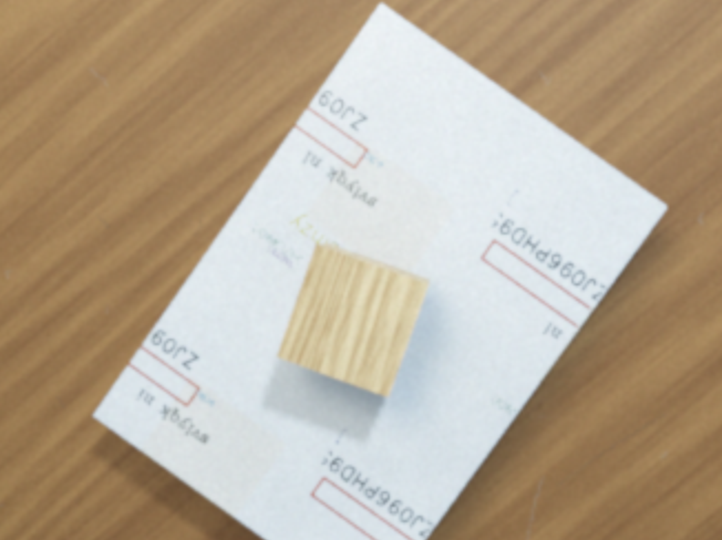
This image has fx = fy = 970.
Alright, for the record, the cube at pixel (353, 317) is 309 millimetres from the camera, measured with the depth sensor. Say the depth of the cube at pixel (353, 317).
That's 309 millimetres.
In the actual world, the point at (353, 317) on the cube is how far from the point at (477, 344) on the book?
It comes to 57 millimetres.
